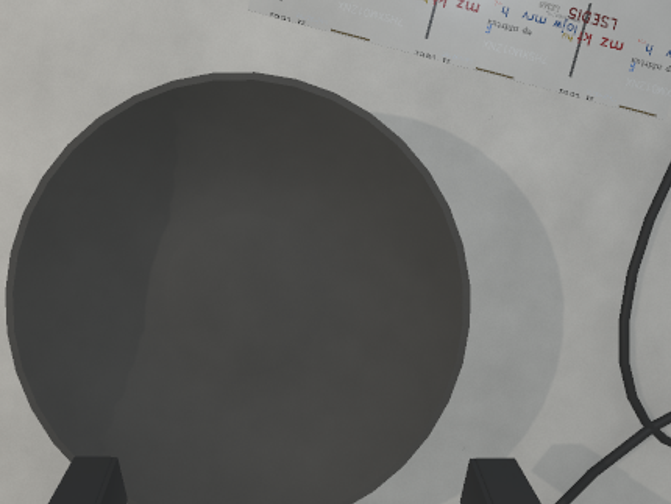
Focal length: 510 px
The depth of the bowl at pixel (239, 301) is 242 mm.
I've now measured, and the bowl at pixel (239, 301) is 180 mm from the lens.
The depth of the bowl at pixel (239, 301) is 180 mm.
